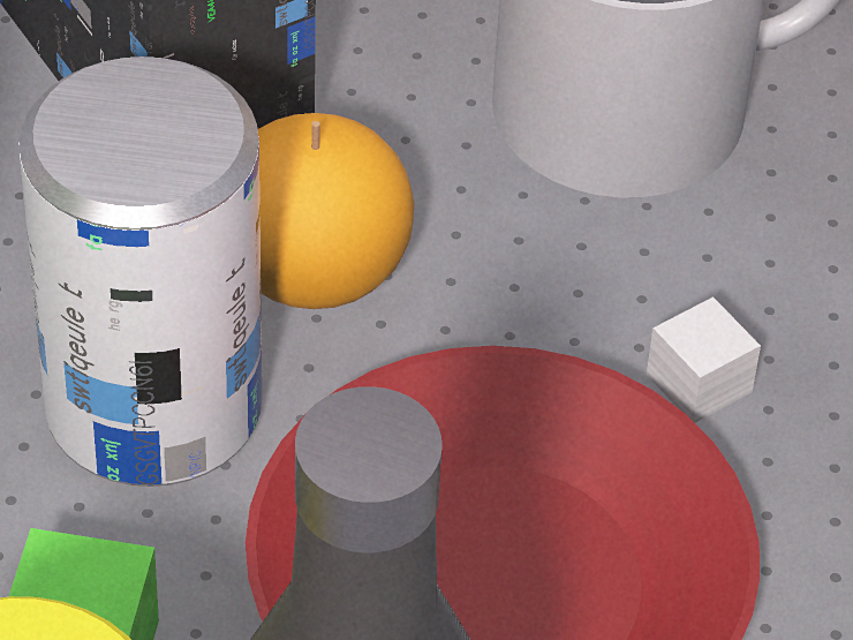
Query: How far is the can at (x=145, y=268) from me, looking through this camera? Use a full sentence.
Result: The scene depth at the can at (x=145, y=268) is 31 in.
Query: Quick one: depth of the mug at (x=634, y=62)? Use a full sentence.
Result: The distance between the lens and the mug at (x=634, y=62) is 35.7 in.
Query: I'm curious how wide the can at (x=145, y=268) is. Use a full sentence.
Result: The span of the can at (x=145, y=268) from edge to edge is 2.5 in.
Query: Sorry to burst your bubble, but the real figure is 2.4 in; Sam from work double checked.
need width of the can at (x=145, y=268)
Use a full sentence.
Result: The true width of the can at (x=145, y=268) is 2.4 in.
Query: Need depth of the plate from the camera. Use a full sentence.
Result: Relative to the camera, the plate sits at a depth of 31.8 in.
